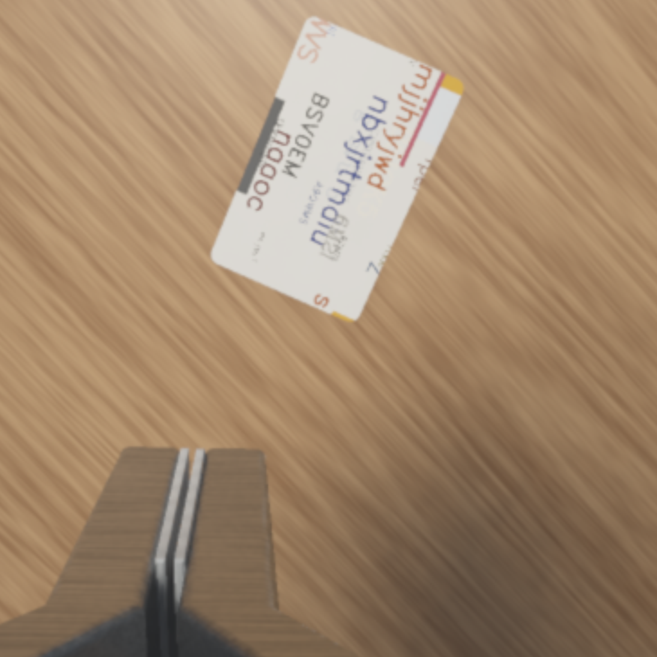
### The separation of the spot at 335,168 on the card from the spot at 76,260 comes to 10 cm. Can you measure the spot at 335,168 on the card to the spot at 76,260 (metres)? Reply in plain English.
A straight line from the spot at 335,168 on the card to the spot at 76,260 would be 0.1 m long.

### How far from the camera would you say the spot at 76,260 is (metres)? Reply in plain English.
The spot at 76,260 has a depth from the camera of 0.306 m.

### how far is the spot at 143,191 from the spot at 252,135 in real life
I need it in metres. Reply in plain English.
The straight-line distance between the spot at 252,135 and the spot at 143,191 is 0.044 m.

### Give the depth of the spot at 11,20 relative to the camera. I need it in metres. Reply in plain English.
Relative to the camera, the spot at 11,20 sits at a depth of 0.285 m.

